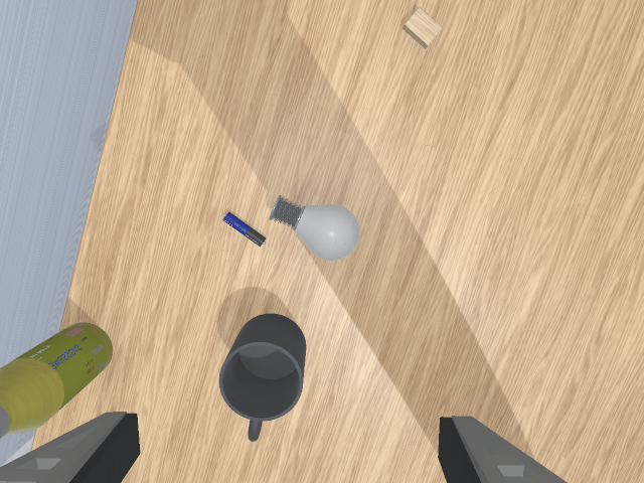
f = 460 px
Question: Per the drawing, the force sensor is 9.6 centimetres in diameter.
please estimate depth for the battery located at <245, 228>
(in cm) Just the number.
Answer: 43.6

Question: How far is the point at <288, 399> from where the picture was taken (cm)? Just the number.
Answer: 40.7

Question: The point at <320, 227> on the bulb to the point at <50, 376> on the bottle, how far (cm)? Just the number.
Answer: 24.9

